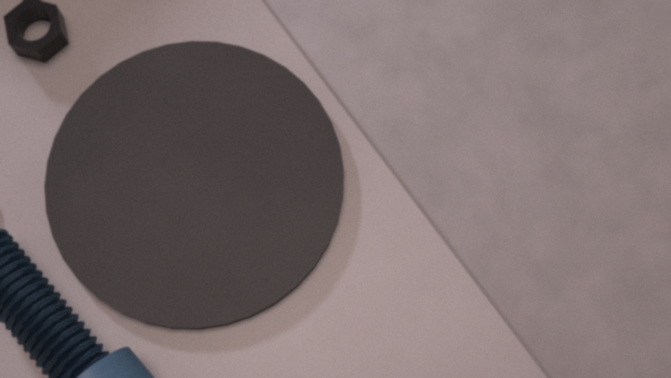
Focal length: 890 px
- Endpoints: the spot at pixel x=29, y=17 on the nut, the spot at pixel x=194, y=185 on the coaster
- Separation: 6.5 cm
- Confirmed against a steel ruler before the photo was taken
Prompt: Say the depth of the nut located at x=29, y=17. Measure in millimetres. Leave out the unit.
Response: 238

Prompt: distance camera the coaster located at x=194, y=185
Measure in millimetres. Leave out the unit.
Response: 227

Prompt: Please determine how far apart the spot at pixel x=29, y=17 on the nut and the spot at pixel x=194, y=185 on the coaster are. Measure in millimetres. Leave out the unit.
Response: 65

